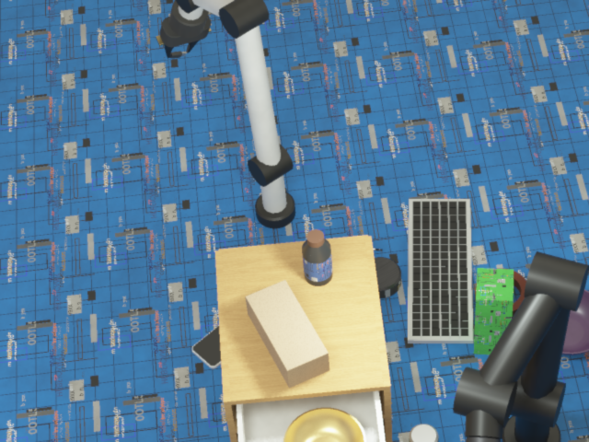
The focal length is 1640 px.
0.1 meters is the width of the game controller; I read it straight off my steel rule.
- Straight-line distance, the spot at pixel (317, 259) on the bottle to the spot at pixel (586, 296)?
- Measured in 3D, the distance from the spot at pixel (317, 259) on the bottle to the spot at pixel (586, 296) is 0.69 meters.
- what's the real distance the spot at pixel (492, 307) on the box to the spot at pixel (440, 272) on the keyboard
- Measured in 3D, the distance from the spot at pixel (492, 307) on the box to the spot at pixel (440, 272) on the keyboard is 0.26 meters.
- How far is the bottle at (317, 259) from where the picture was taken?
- Along the camera's viewing axis, the bottle at (317, 259) is 2.82 meters out.
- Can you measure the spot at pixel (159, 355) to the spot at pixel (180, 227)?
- Measured point to point, the spot at pixel (159, 355) and the spot at pixel (180, 227) are 0.32 meters apart.
